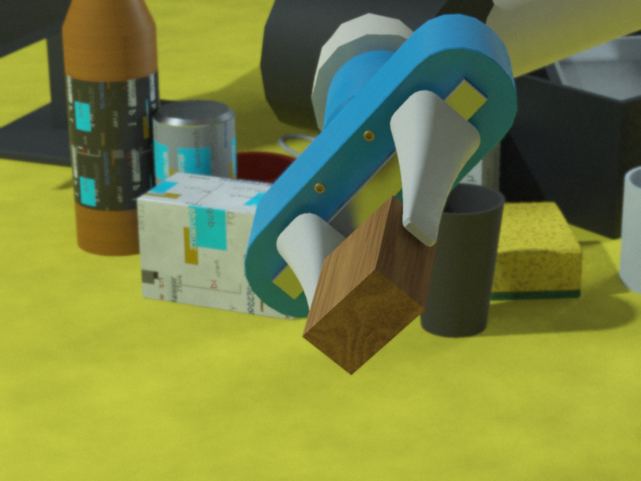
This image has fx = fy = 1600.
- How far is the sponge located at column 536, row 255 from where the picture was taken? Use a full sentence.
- The camera sees the sponge located at column 536, row 255 at a depth of 122.3 cm.
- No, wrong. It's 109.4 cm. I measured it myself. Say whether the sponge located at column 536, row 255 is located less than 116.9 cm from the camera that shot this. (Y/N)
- Y.
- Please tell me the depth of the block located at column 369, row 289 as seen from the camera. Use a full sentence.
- Seen from the camera, the block located at column 369, row 289 lies at a depth of 53.9 cm.
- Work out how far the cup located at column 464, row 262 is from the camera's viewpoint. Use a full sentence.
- In camera coordinates, the cup located at column 464, row 262 has a depth of 102.3 cm.
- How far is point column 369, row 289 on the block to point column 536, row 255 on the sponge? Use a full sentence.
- A straight line from point column 369, row 289 on the block to point column 536, row 255 on the sponge would be 57 cm long.
